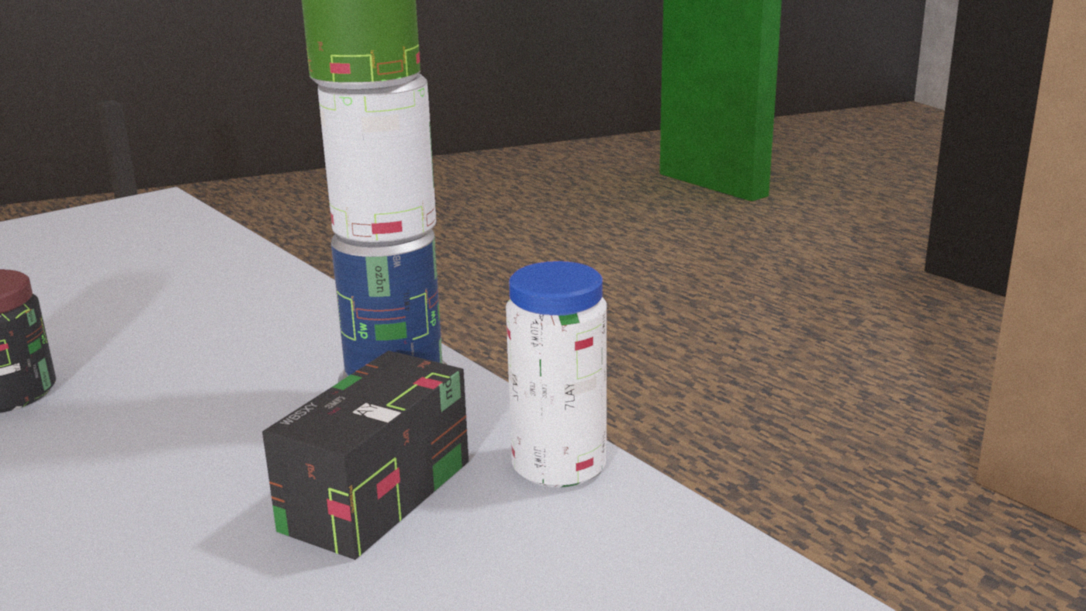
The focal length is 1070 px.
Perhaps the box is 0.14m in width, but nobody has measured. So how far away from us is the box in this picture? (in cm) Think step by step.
Actual size: about 9.6 cm
Edges: (329, 387), (410, 513)
Size in pixels = sqrt((410 - 329)^2 + (513 - 387)^2) = 150 px
Depth = focal length * actual size / size in pixels = 1070 * 9.6 / 150 = 68.5 cm
